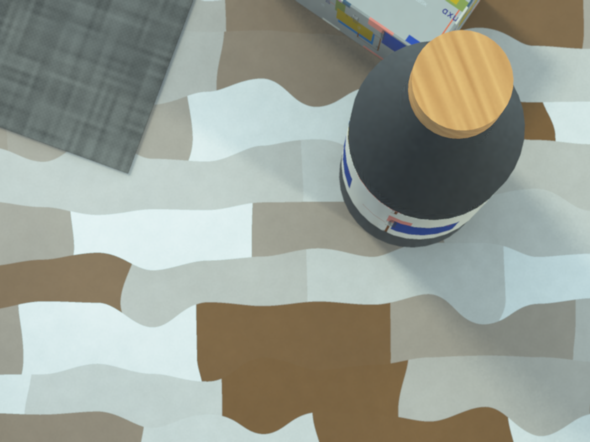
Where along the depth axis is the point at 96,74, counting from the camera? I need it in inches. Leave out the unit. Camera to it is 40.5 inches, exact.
40.5

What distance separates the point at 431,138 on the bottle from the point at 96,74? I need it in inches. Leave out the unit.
12.3

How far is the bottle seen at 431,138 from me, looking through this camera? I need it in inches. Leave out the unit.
30.2

